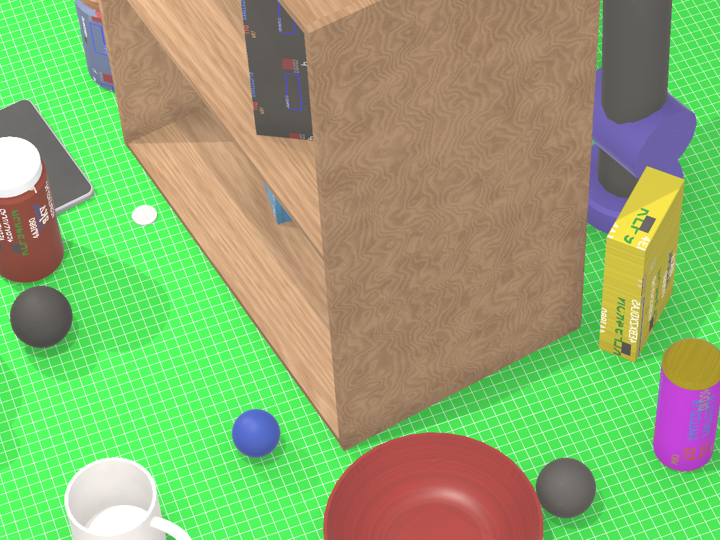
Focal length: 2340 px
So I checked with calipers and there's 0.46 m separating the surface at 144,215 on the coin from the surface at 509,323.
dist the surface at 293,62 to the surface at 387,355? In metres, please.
0.33
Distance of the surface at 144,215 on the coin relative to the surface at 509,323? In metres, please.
0.46
